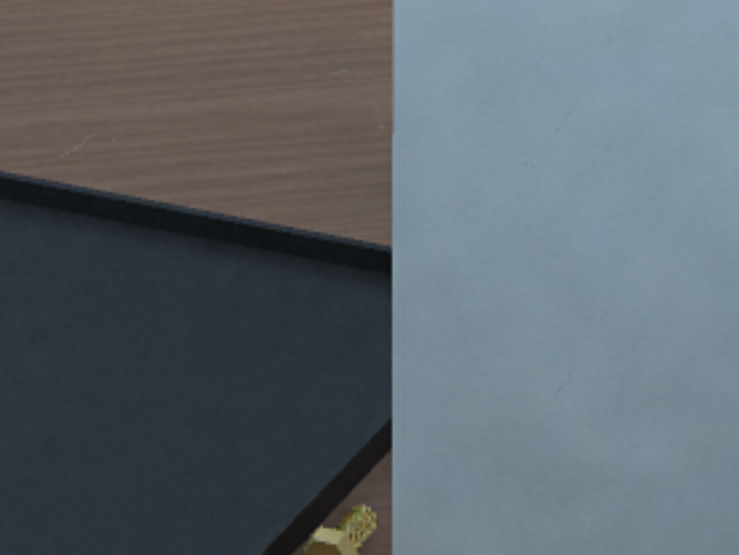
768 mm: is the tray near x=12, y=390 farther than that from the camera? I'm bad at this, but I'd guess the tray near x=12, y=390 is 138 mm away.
Yes.
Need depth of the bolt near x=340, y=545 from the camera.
About 1335 mm.
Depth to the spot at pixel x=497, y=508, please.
About 1099 mm.
